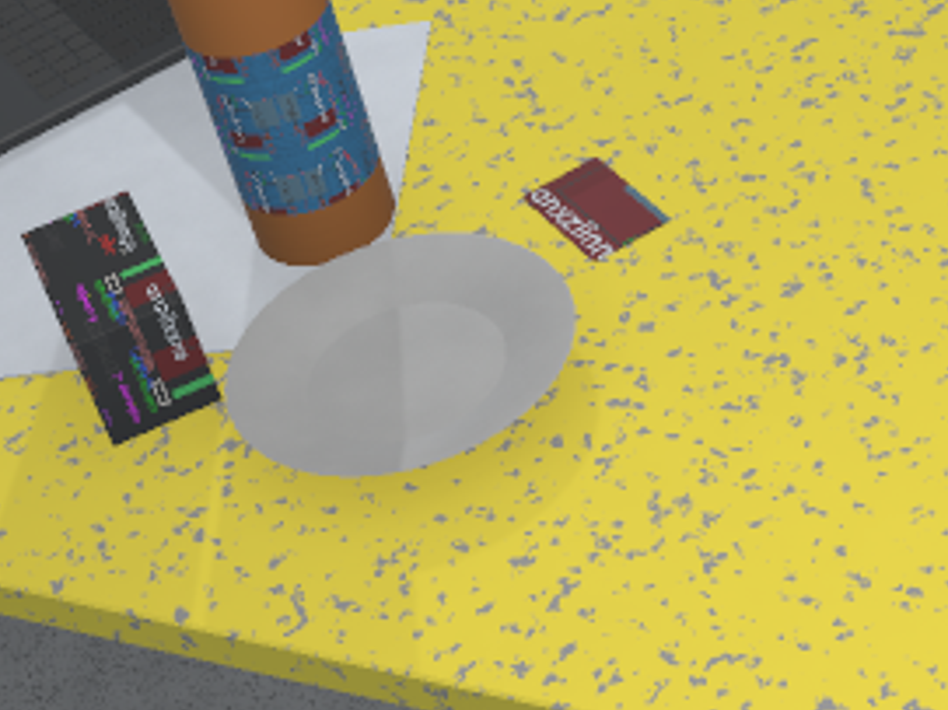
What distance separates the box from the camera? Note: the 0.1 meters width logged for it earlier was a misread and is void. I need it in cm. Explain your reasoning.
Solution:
Physical size ≈ 6.5 cm
Edges: (67, 341), (176, 293)
Apparent size = √((176 - 67)² + (341 - 293)²) = 119 px
Focal length ≈ 2630 px
Depth = focal length × physical size / apparent size = 2630 × 6.5 / 119 = 143.7 cm
